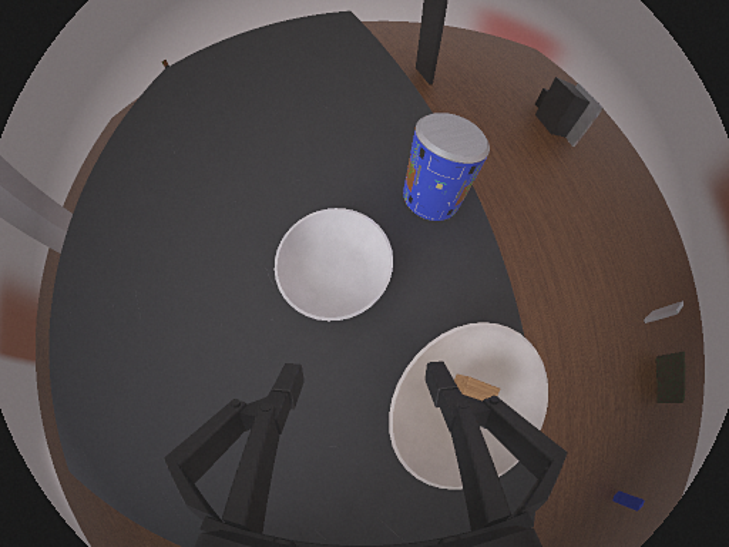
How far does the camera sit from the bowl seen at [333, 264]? About 26.2 cm.
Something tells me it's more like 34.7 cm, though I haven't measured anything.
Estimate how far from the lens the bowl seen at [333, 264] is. About 26.2 cm.
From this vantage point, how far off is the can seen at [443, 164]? About 18.9 cm.
